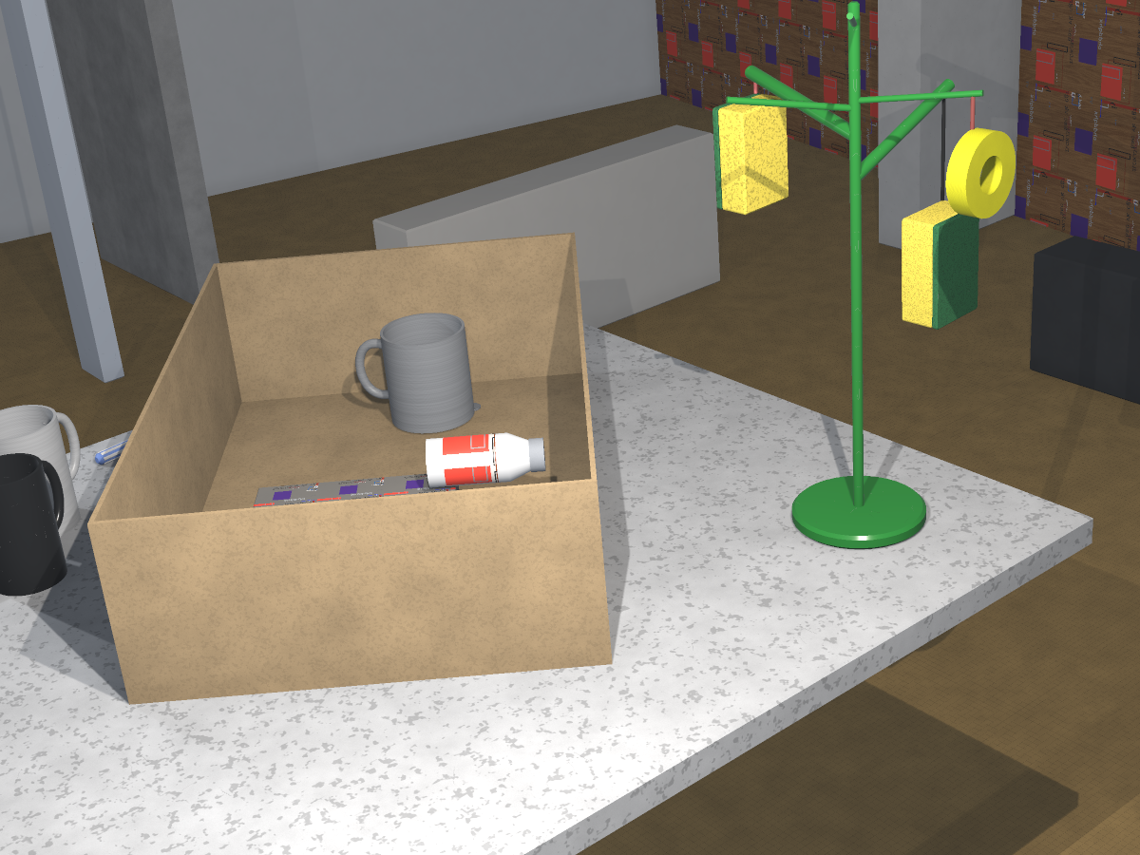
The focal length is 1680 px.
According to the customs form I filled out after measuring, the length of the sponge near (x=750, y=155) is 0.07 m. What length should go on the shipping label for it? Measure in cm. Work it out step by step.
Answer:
Physical size ≈ 7.0 cm, as given
There's nothing to calculate: the length is 7.0 cm.
